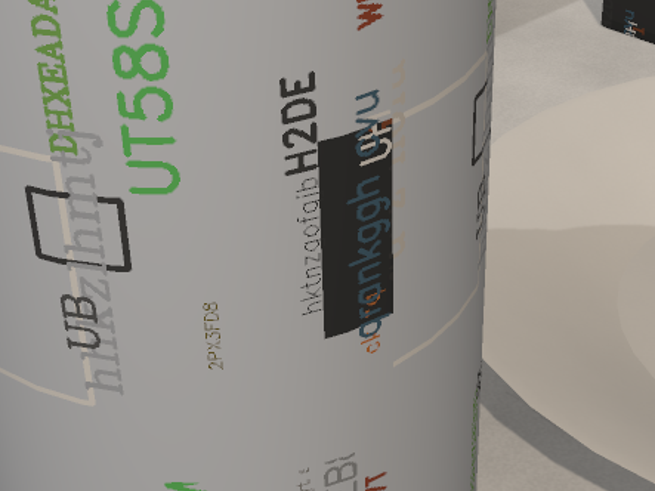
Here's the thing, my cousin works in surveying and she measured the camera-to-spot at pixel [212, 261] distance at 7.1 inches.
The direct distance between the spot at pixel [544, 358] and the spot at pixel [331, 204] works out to 5.4 inches.
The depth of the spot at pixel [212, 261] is 7.1 inches.
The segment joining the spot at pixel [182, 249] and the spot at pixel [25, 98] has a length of 1.1 inches.
